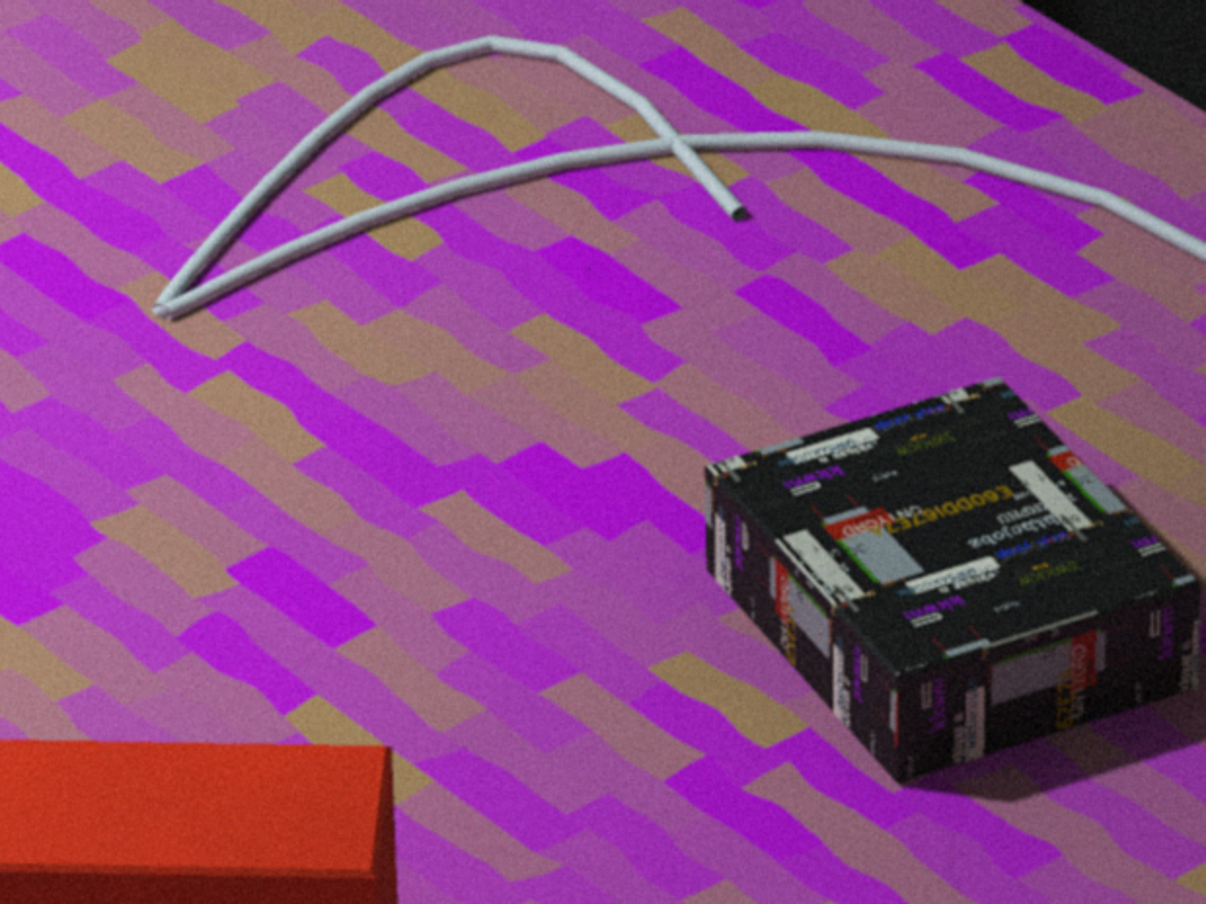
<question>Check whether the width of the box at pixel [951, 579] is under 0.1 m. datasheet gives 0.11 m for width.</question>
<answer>no</answer>
